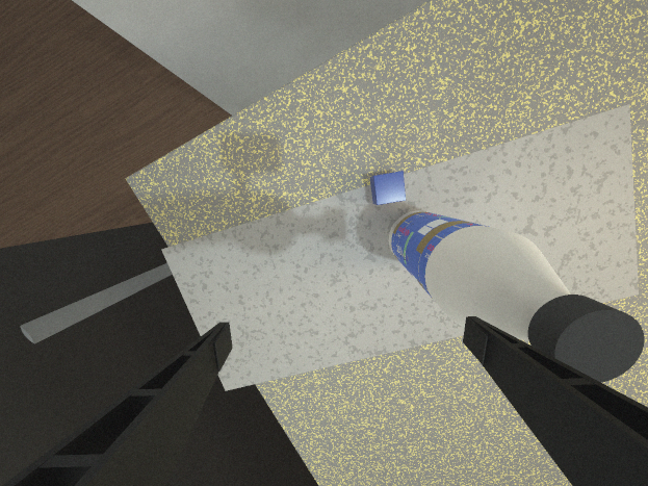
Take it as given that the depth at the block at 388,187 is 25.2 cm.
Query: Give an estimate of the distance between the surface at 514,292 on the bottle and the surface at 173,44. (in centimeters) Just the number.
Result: 71.9
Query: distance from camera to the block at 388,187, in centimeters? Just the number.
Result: 25.2
